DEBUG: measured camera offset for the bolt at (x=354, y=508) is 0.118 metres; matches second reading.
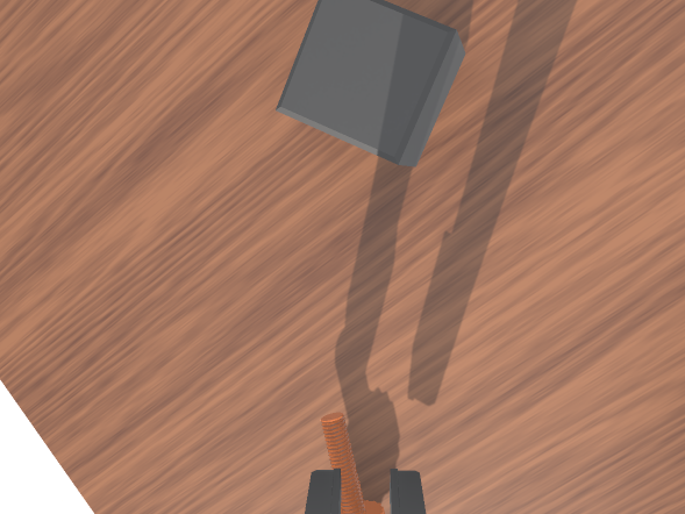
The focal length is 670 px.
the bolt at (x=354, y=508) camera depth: 0.118 metres
